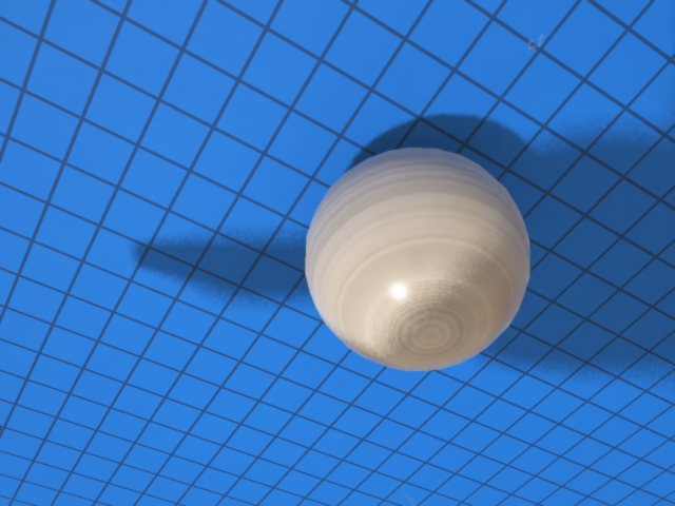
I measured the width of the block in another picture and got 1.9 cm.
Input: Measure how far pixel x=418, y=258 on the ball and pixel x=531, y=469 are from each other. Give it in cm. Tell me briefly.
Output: I'd say 12.1 cm.
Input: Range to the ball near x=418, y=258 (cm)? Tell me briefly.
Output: Roughly 9.6 cm from the viewpoint.
